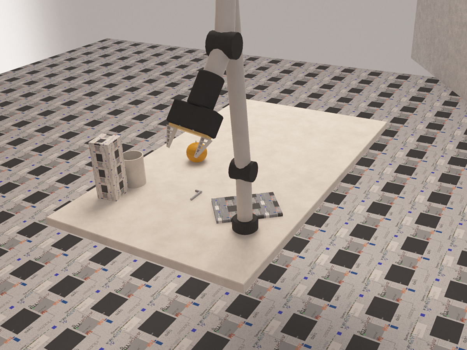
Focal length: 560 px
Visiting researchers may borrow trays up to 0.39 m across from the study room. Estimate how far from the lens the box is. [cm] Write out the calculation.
Physical span ≈ 21.0 cm
Edges: (103, 134), (113, 200)
Apparent span = √((113 - 103)² + (200 - 134)²) = 67 px
Distance = focal length · physical span / apparent span = 560 · 21.0 / 67 = 175.5 cm
